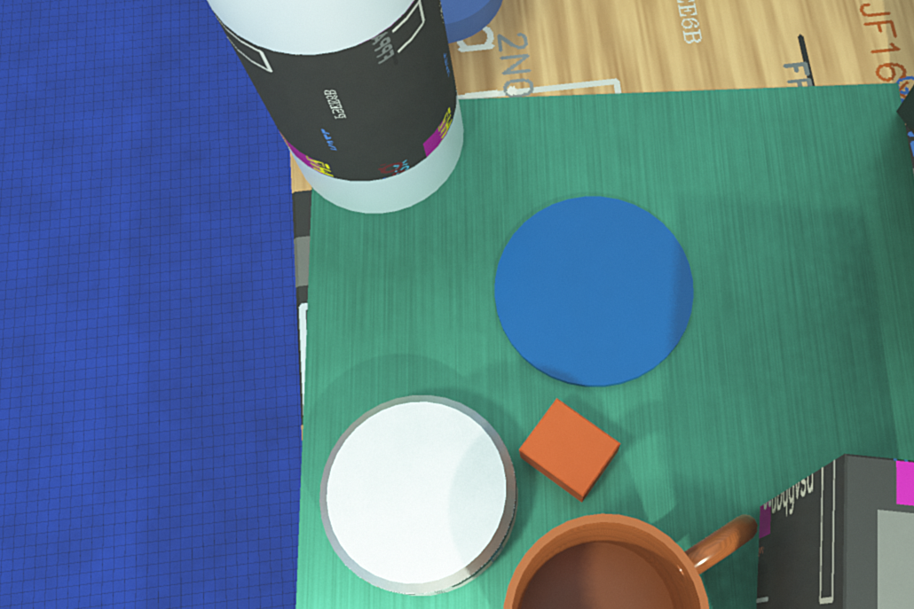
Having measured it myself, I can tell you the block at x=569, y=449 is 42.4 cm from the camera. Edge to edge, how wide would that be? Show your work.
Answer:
Distance ≈ 42.4 cm (as stated)
Endpoints: (536, 425), (602, 473)
Span in the image = sqrt((602 - 536)^2 + (473 - 425)^2) = 82 px
Focal length ≈ 1050 px
True span = distance * span in the image / focal length = 42.4 * 82 / 1050 = 3.3 cm
